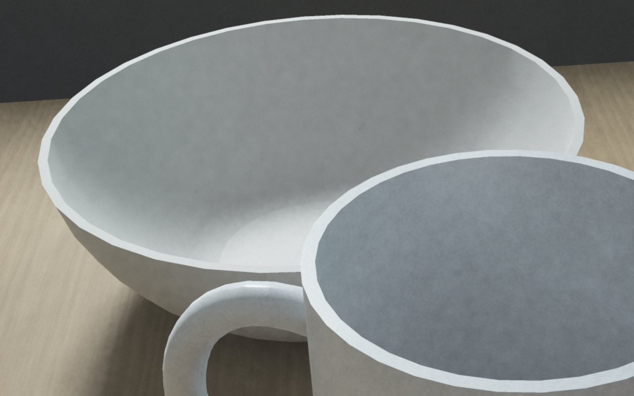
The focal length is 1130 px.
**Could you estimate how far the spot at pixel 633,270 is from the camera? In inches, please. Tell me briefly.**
The spot at pixel 633,270 sits about 10.1 in away.

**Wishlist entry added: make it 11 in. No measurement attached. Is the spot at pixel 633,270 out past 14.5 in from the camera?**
no

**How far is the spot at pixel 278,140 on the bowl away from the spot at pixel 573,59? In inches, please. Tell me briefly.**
My estimate is 10.4 in.

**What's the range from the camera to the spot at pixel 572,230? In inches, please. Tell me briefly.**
It's roughly 10.3 in from the lens.

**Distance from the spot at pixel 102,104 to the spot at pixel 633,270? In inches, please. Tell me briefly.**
~8.5 in

